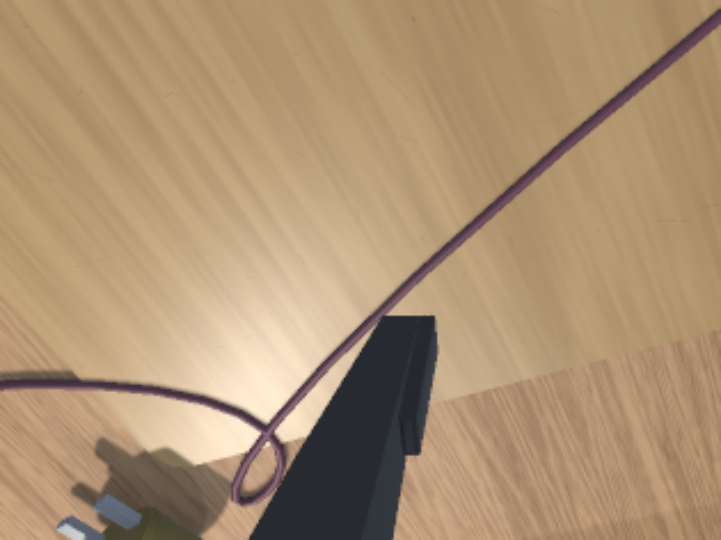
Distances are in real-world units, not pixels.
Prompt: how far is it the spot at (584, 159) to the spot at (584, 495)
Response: About 16.3 cm

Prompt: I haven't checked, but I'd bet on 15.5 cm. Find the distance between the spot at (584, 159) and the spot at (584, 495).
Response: About 16.3 cm

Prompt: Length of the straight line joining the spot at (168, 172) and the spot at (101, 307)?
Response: About 6.4 cm

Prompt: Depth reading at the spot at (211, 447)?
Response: About 36.2 cm

